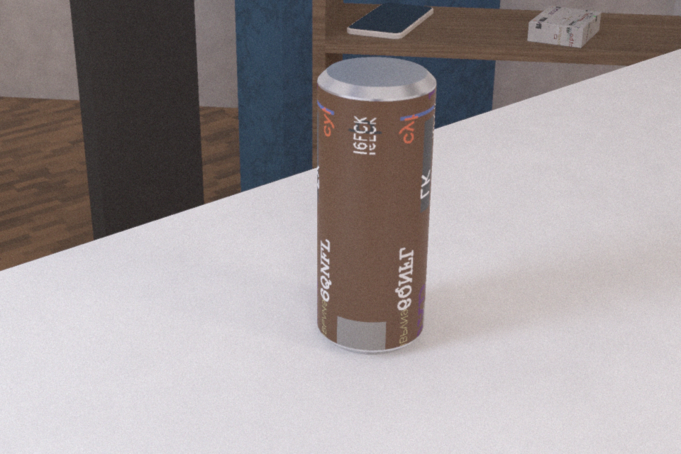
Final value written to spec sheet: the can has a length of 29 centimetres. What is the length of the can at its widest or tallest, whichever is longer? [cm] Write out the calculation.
Actual size = 29.0 cm (from the question)
So the length is 29.0 cm.
